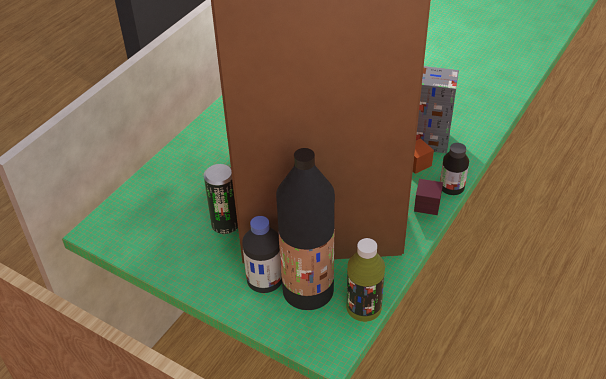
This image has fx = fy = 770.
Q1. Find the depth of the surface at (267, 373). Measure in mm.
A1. 1964 mm

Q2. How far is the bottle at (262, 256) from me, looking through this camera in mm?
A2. 1250 mm

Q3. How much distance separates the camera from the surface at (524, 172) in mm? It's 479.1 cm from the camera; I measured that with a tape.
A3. 4791 mm

